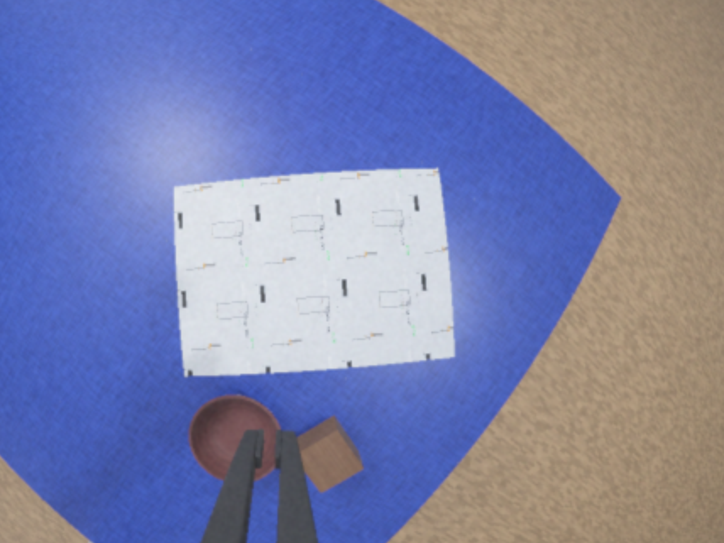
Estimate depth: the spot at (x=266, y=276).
42.3 cm
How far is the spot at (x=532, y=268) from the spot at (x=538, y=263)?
1.2 cm
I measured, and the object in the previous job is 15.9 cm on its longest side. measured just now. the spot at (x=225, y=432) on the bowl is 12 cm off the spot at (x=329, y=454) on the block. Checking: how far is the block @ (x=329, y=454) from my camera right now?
37.2 cm
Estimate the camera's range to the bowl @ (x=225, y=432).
40.4 cm
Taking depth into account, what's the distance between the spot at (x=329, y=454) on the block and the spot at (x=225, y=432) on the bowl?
12 cm
